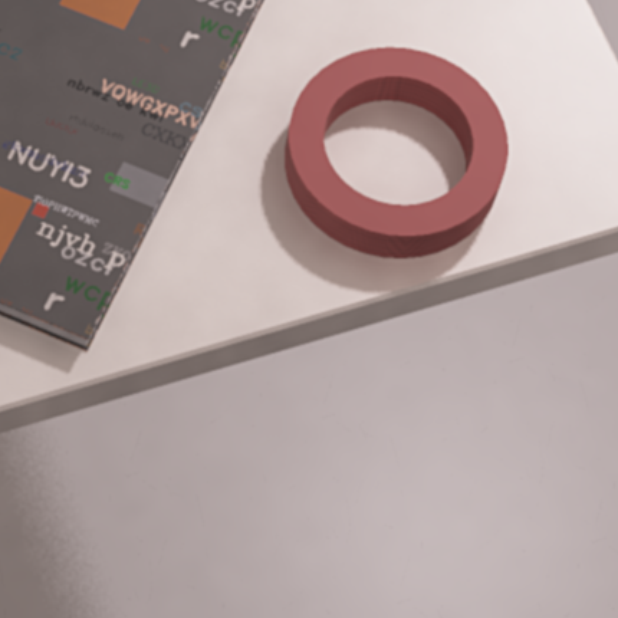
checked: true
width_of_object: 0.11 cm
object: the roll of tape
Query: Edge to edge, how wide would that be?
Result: It looks closer to 0.11 m, so I'd double-check that 0.11 cm.
